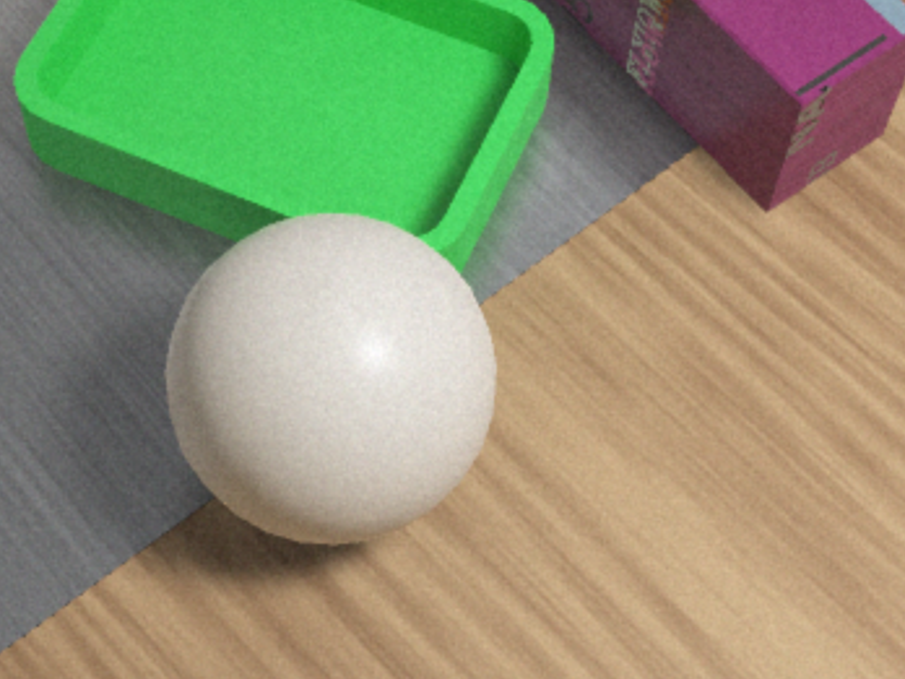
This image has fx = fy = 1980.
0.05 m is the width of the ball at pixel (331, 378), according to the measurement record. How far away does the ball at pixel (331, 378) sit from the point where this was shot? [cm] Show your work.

Physical size ~ 5.0 cm, as given
Opposite edges: (215, 494), (445, 264)
Size in the image = sqrt((445 - 215)**2 + (494 - 264)**2) = 325 px
Depth = focal length * physical size / size in the image = 1980 * 5.0 / 325 = 30.5 cm
